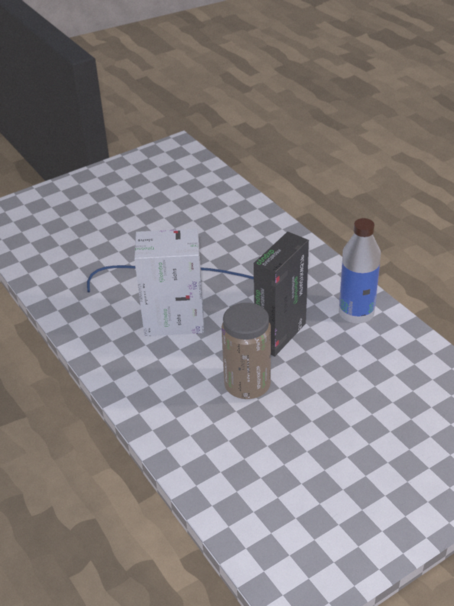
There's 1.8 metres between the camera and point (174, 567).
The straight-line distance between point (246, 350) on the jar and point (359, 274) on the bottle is 0.24 metres.
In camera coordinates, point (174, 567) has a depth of 1.8 metres.
